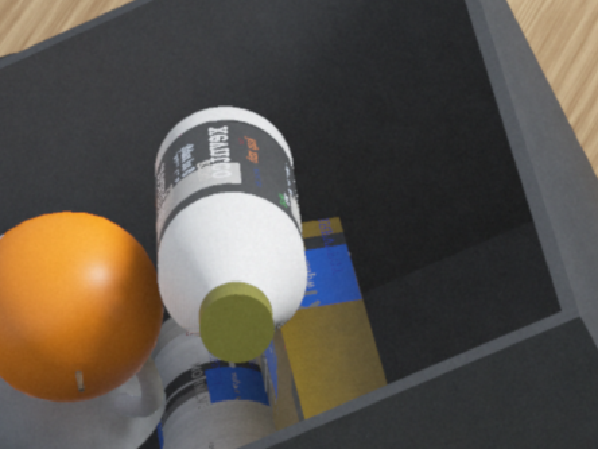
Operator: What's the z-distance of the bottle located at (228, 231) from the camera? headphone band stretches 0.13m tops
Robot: I'd say 1.32m.
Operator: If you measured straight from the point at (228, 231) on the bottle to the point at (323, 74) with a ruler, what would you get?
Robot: 0.21m or so.
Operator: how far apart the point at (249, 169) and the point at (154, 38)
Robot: About 0.13m, straight-line.
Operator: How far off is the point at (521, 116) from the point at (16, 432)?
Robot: Just about 0.3m.
